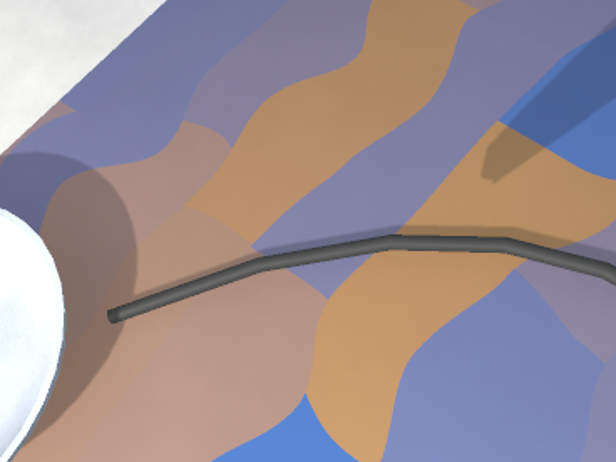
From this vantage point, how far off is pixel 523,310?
255 millimetres

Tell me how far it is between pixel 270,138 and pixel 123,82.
90 millimetres

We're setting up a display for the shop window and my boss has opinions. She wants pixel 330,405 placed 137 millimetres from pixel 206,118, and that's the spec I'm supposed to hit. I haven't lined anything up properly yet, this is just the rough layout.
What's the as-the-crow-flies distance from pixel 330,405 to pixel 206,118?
149 millimetres

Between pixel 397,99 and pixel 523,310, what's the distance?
110 millimetres

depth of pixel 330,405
257 millimetres

